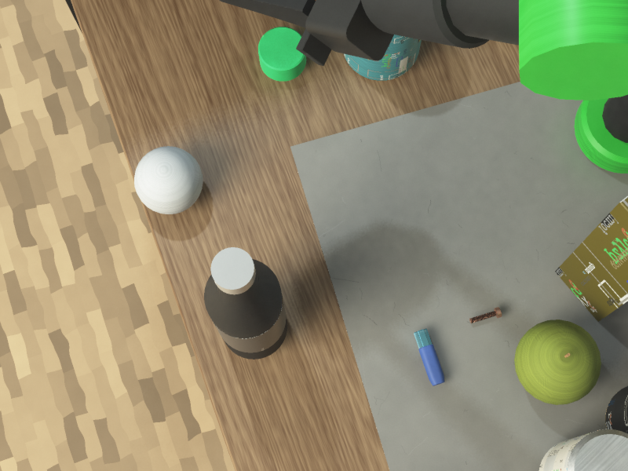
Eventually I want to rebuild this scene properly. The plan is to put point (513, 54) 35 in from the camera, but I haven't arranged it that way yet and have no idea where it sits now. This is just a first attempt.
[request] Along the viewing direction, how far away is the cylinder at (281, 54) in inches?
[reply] 39.2
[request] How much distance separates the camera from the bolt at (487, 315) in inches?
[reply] 37.4
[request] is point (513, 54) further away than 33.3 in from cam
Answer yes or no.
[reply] Yes
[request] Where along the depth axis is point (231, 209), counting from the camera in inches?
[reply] 38.9
